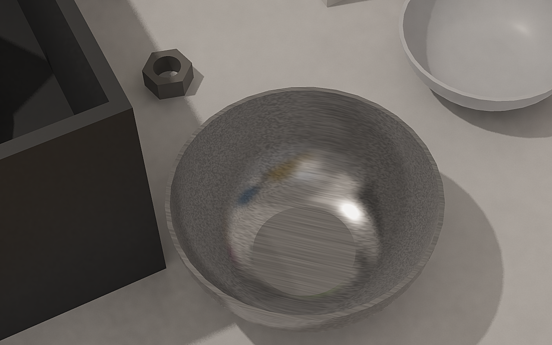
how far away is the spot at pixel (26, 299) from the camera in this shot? 25.3 inches
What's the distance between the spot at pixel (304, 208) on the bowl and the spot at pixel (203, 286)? 5 inches
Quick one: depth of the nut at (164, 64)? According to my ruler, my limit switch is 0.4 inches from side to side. 30.8 inches
